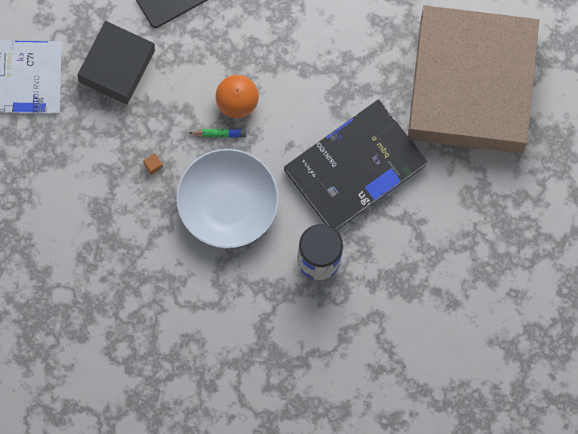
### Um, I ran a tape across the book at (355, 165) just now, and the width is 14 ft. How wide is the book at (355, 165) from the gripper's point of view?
14 ft can't be right. It looks like about 0.5 ft.

